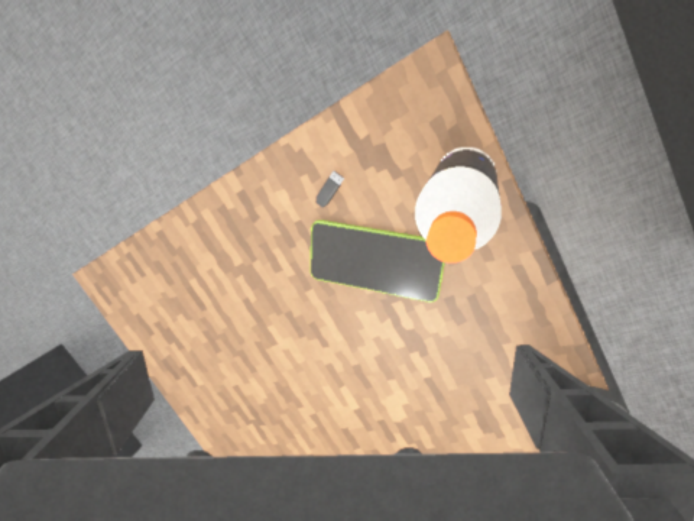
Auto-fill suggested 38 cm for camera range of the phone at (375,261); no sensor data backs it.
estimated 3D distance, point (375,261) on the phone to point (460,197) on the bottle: 21 cm
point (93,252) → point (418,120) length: 183 cm
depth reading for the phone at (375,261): 47 cm
